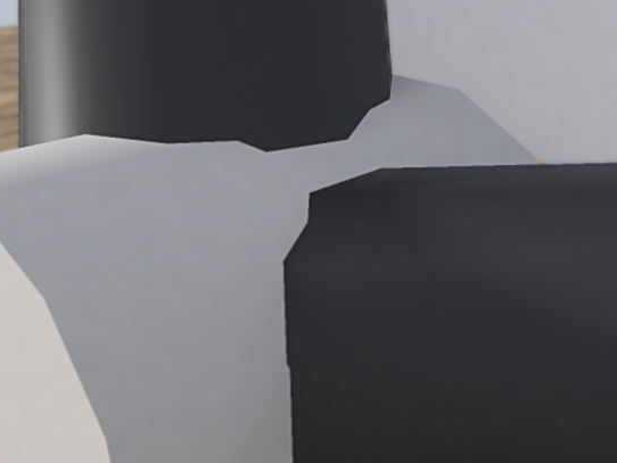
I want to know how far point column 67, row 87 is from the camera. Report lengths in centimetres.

18.8

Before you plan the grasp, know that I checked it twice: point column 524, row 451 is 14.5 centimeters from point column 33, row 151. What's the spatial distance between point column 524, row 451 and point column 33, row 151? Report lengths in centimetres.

14.5

